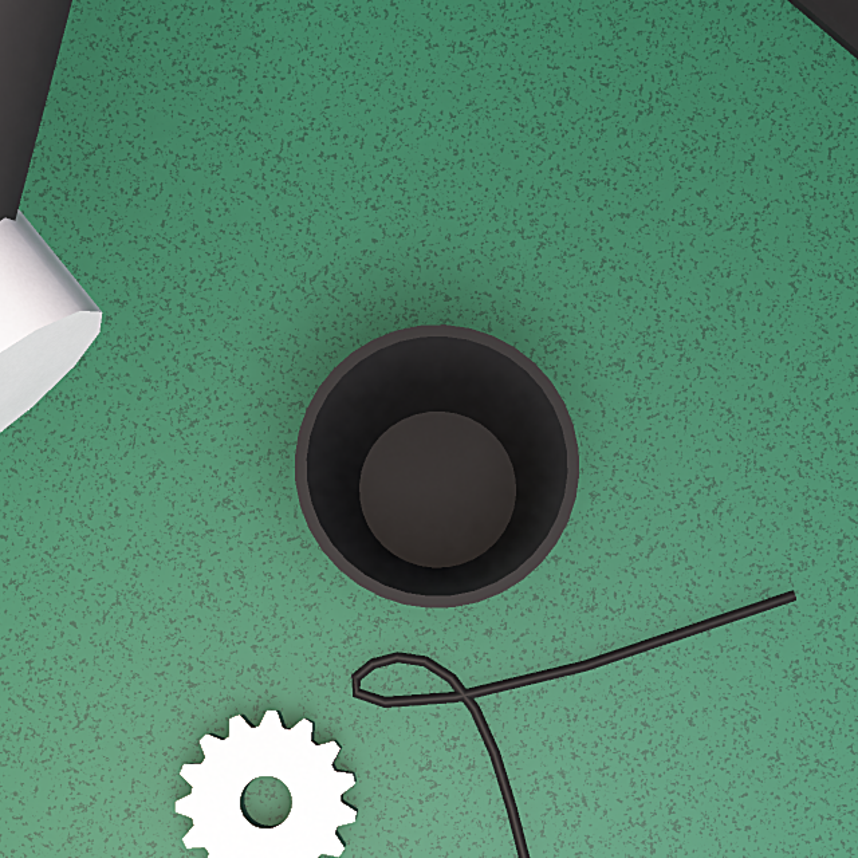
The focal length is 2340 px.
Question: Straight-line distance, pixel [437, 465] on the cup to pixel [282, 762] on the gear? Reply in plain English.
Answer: Somewhere around 9.4 cm.

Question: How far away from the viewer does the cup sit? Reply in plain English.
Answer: 66.2 cm, roughly.

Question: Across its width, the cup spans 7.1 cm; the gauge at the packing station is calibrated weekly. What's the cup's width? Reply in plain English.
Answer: 7.1 cm

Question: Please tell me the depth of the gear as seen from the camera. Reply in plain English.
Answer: 63.8 cm from the camera.

